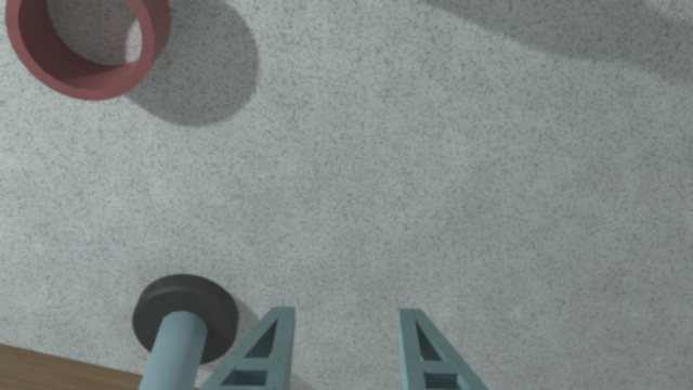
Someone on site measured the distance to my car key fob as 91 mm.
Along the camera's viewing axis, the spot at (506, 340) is 616 mm out.
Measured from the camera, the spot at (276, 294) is 587 mm away.
